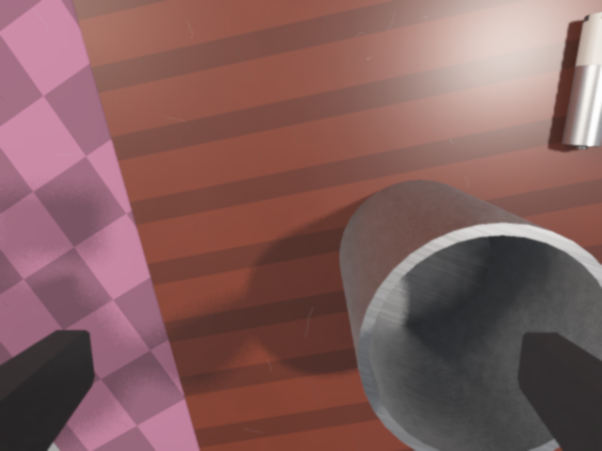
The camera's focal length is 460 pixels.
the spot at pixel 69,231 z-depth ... 21.4 cm
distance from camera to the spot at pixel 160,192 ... 20.6 cm
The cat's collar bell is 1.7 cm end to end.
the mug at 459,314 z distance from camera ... 20.7 cm
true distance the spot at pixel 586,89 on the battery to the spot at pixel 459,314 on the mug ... 10.5 cm
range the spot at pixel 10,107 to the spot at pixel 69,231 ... 5.9 cm
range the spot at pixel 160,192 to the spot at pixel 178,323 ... 6.3 cm
